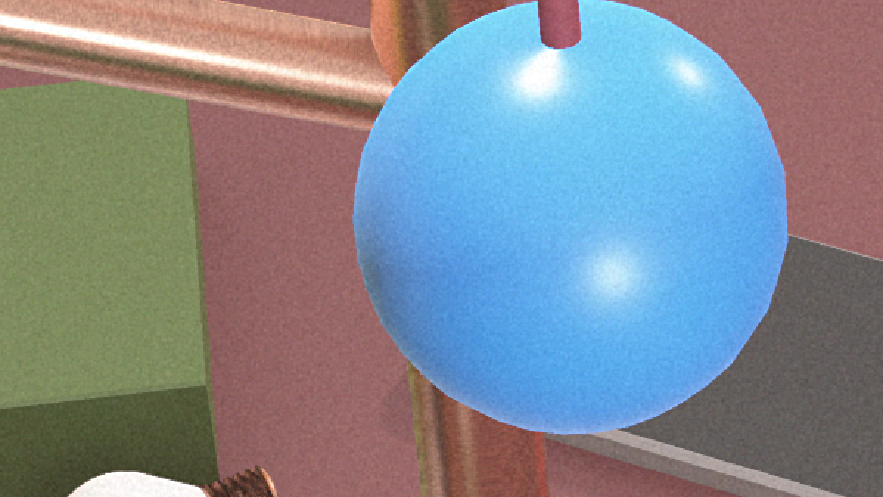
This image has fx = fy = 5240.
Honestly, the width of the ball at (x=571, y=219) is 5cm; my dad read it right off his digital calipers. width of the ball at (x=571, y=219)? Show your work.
True size ≈ 5.0 cm (from the question)
No estimate is needed, so the answer is 5.0 cm.
